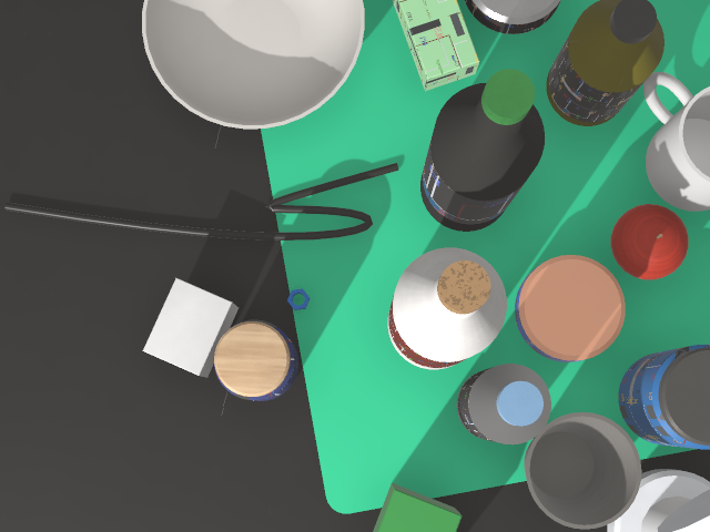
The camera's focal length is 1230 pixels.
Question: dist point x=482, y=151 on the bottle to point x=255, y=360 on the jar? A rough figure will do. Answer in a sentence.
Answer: The 3D distance between point x=482, y=151 on the bottle and point x=255, y=360 on the jar comes to 24 centimetres.

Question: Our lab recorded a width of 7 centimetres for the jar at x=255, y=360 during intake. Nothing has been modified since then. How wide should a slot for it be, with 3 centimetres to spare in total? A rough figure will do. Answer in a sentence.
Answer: Going by the figure you gave, it's 10 centimetres.

